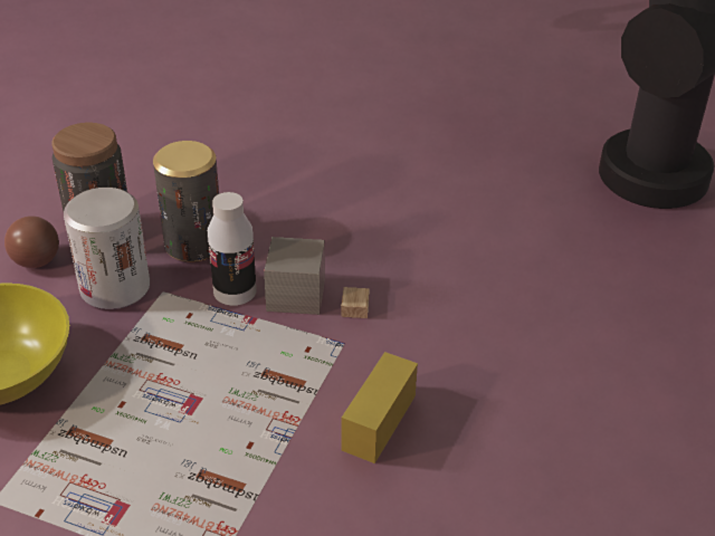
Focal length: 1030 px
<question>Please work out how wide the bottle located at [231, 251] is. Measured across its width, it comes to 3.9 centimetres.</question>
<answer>Using the given value, 3.9 centimetres.</answer>
